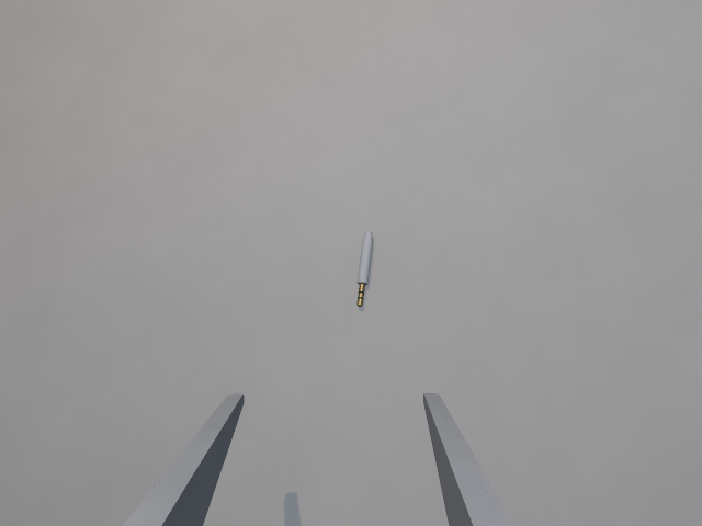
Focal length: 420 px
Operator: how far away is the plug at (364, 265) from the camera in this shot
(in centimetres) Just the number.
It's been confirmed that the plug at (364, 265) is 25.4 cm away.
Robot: 25.4
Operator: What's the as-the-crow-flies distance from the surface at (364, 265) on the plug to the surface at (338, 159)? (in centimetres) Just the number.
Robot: 8.2
